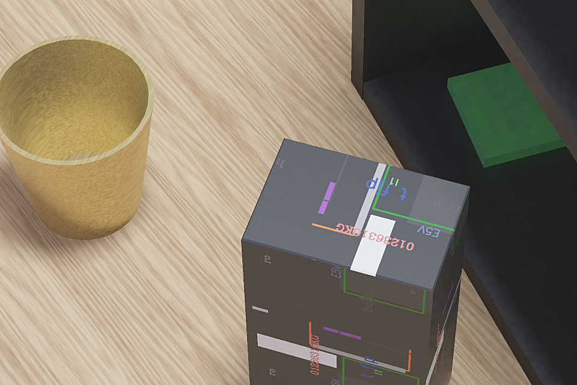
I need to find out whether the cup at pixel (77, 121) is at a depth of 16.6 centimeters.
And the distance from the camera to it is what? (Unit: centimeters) 115.5 centimeters
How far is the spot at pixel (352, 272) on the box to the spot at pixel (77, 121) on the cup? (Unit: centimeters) 29 centimeters
